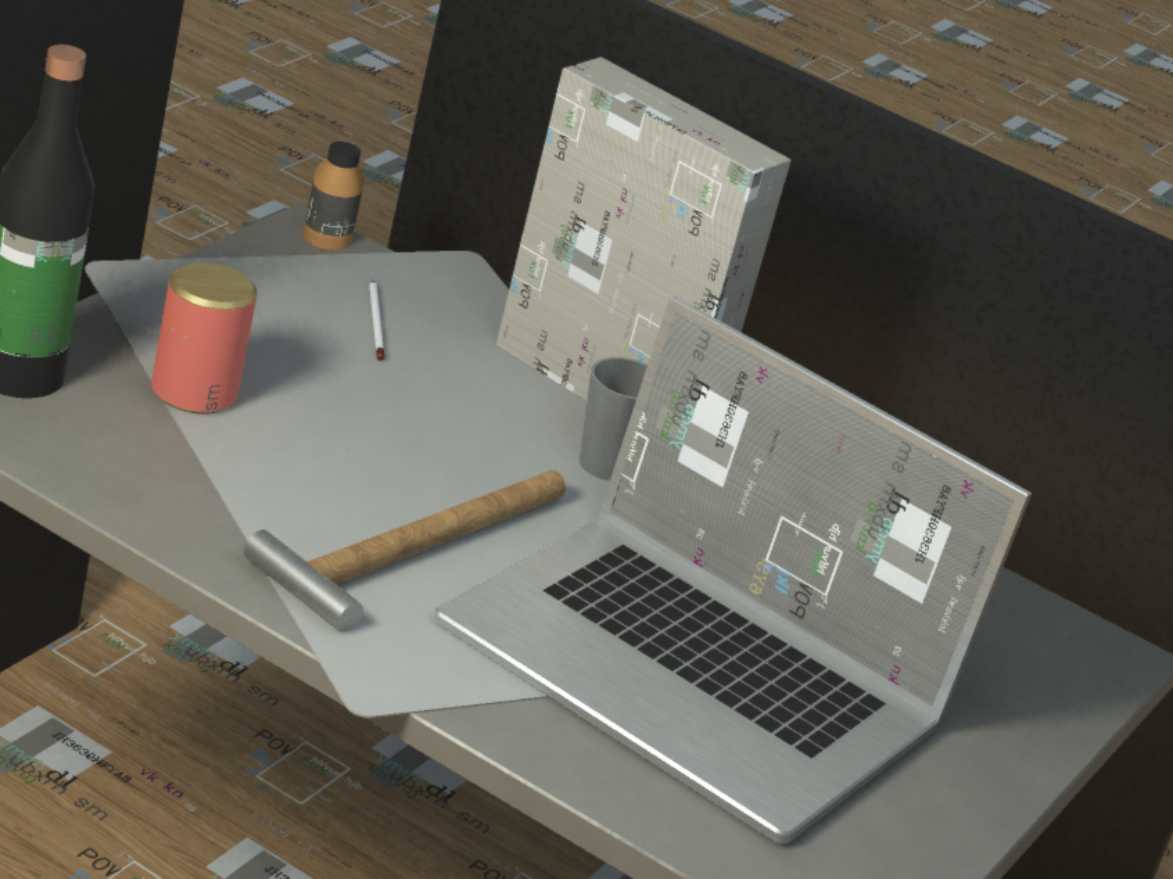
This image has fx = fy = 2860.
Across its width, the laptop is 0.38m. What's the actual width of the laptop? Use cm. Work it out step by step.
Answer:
True span = 38.0 cm (from the question)
So the width is 38.0 cm.
